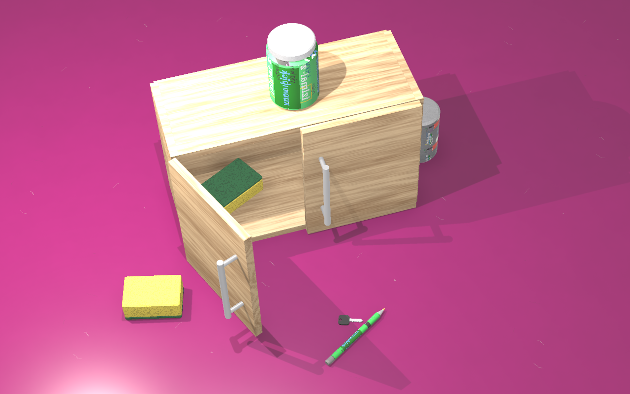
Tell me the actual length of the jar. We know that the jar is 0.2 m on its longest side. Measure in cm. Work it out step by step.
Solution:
Real size = 20.0 cm (as stated)
Answer: 20.0 cm
